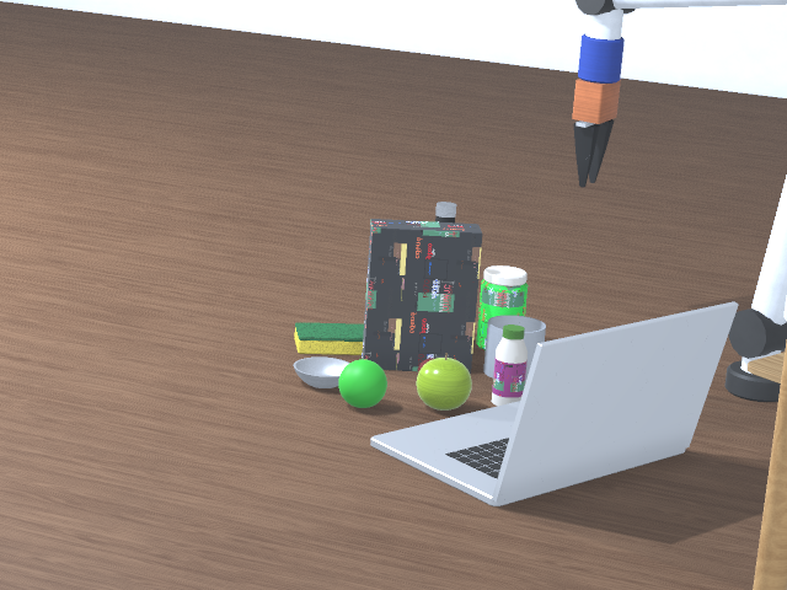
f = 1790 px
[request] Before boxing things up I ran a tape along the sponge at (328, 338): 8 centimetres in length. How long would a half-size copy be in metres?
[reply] 0.04 metres.
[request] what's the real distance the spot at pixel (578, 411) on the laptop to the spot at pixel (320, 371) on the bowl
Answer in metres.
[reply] 0.42 metres.
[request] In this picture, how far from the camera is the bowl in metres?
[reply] 2.07 metres.
